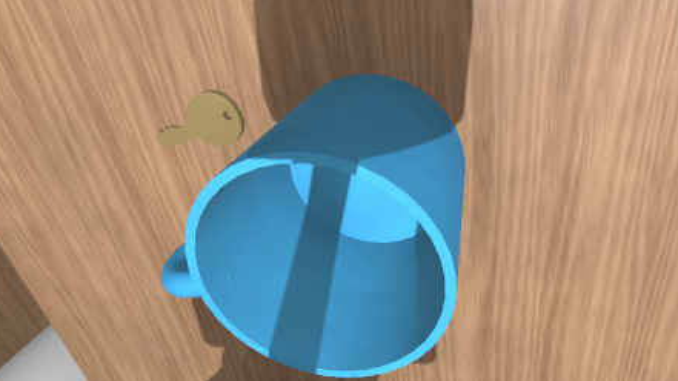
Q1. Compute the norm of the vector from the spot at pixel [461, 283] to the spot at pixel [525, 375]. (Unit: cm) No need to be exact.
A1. approx. 7 cm

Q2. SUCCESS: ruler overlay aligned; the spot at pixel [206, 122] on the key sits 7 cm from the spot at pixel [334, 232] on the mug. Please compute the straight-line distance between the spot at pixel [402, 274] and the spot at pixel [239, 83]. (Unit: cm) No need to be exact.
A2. approx. 10 cm

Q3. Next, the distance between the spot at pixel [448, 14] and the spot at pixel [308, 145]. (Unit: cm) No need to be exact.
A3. approx. 8 cm

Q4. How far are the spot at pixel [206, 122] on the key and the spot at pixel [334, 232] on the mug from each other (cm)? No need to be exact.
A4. 7 cm

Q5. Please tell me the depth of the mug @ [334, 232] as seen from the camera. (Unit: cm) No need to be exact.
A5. approx. 20 cm

